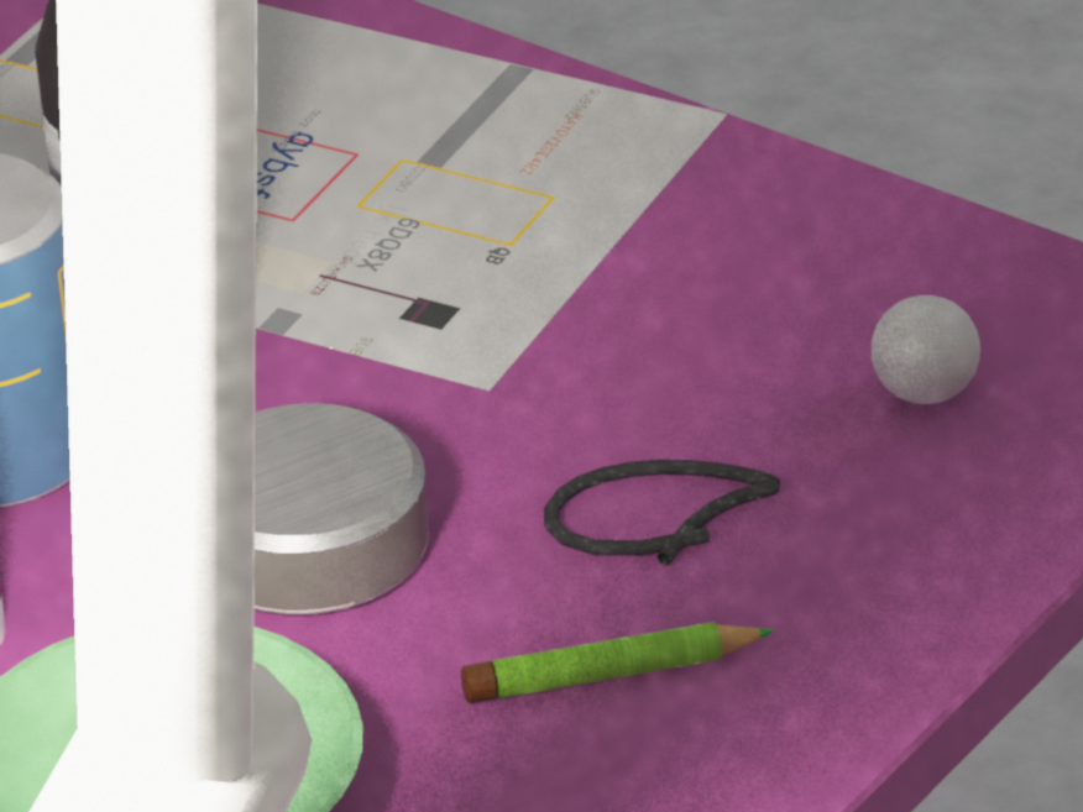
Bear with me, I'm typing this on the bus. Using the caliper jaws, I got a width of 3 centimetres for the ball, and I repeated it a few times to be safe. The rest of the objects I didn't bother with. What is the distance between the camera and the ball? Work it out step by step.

Actual size = 3.0 cm, as given
Edge pixels: (872, 349), (979, 349)
Size in pixels = 979 - 872 = 107 px
Focal length ≈ 4180 px
Depth = focal length · actual size / size in pixels = 4180 · 3.0 / 107 = 117.2 cm
